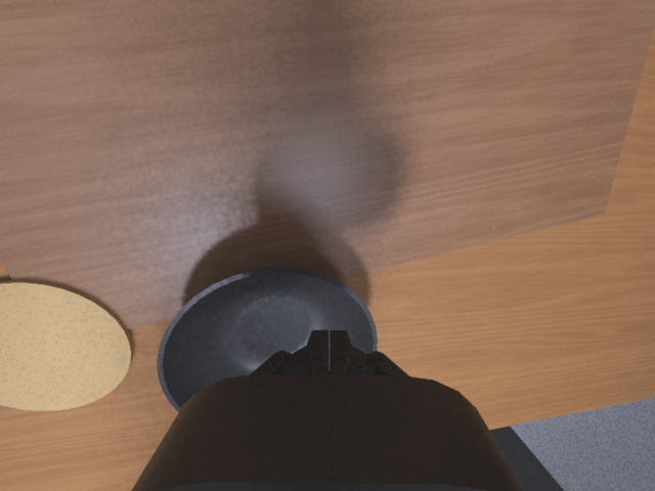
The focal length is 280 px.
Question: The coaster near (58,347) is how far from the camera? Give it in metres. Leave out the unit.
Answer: 0.185

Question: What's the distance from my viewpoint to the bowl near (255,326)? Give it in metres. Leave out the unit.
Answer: 0.211

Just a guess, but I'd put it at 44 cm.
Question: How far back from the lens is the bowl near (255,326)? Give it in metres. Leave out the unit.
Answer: 0.211

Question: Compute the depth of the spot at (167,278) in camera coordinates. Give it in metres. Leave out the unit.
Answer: 0.188

